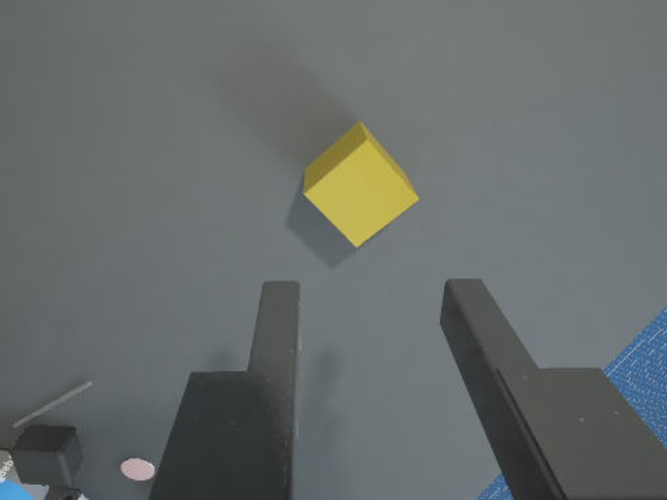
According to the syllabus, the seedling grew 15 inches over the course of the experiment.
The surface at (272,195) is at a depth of 9.5 inches.
